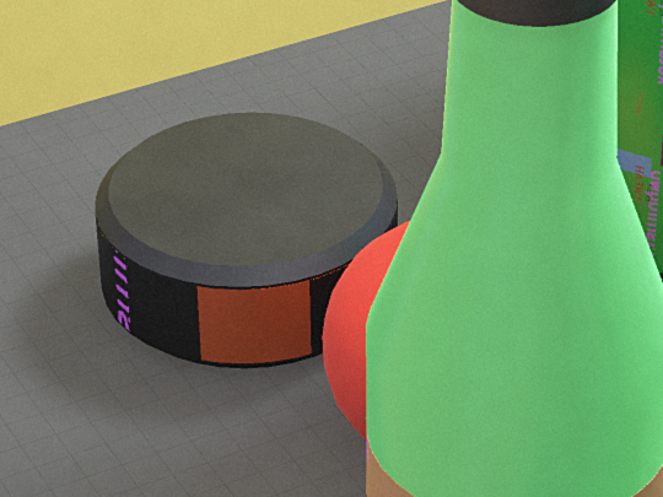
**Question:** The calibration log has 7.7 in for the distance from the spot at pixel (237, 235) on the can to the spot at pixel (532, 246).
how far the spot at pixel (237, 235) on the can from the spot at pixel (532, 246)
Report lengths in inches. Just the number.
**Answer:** 7.7

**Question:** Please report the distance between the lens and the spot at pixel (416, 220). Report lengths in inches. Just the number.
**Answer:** 14.5

